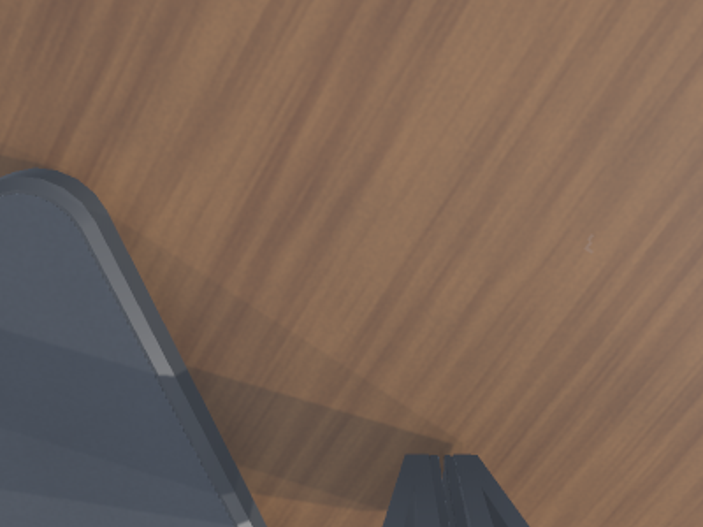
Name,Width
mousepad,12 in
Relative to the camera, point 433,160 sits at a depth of 4 in.
